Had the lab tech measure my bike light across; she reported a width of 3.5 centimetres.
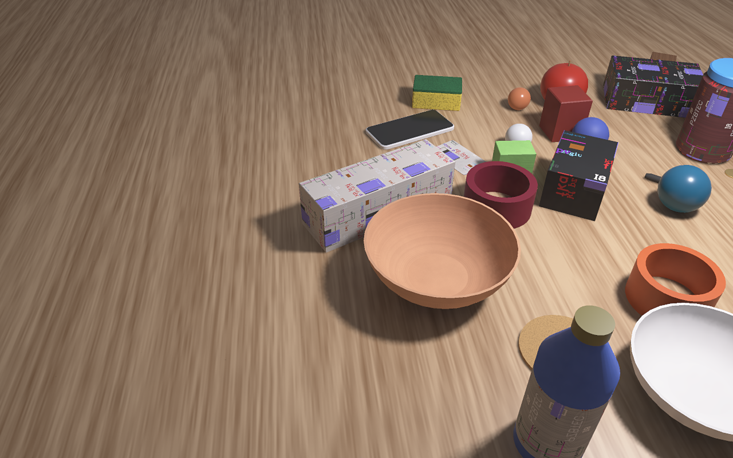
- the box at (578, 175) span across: 8 centimetres.
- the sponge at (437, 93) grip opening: 8 centimetres.
